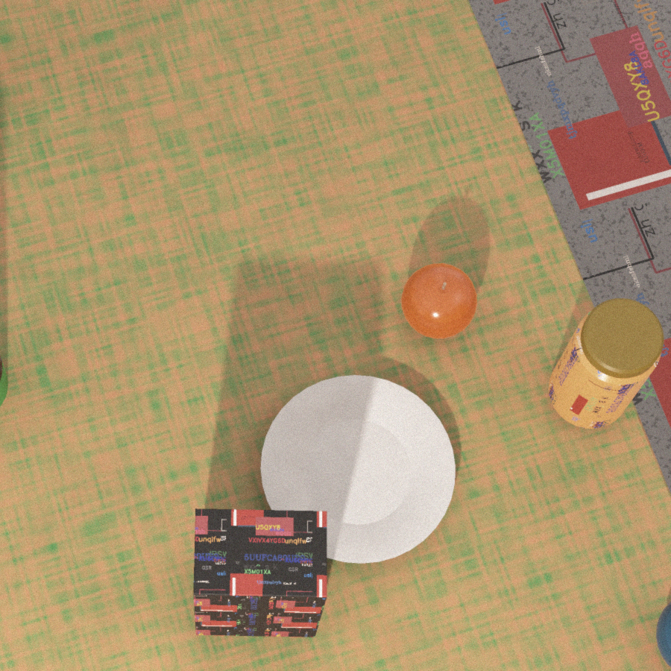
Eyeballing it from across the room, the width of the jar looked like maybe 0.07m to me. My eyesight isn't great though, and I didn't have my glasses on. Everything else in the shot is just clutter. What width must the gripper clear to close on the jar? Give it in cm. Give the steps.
Distance from the camera ≈ 130.4 cm
Edges: (571, 338), (640, 387)
Apparent span = sqrt((640 - 571)^2 + (387 - 338)^2) = 85 px
Focal length ≈ 1760 px
Actual span = distance from the camera * apparent span / focal length = 130.4 * 85 / 1760 = 6.3 cm
